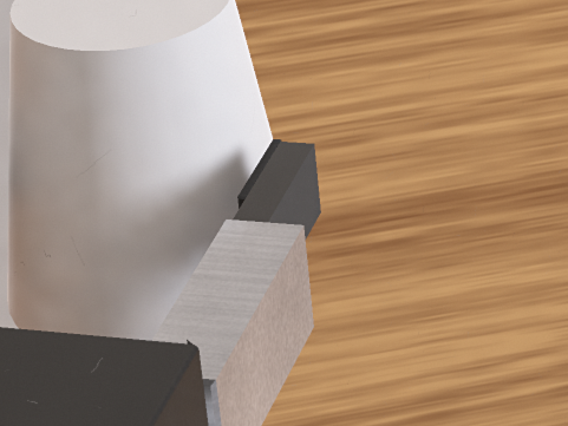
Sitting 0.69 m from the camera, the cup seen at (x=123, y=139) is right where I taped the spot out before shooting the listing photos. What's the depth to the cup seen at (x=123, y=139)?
0.69 m.
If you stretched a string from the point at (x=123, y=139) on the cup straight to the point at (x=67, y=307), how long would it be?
Around 0.049 m.
